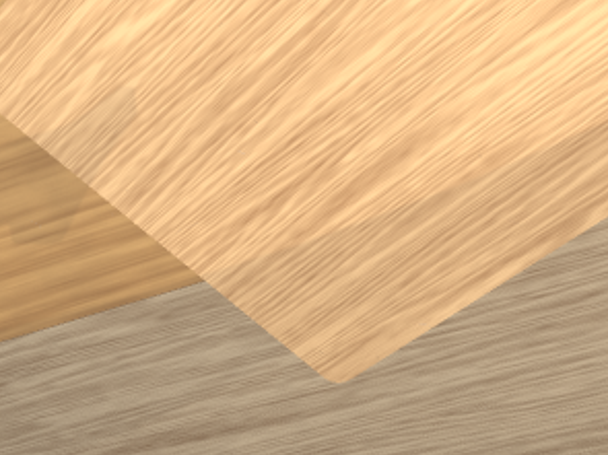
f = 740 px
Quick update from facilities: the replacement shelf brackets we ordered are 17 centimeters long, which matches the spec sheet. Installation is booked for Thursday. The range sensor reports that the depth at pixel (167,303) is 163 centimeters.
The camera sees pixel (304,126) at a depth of 44 centimeters.
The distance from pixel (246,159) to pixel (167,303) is 123 centimeters.
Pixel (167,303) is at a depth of 163 centimeters.
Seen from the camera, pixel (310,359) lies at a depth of 55 centimeters.
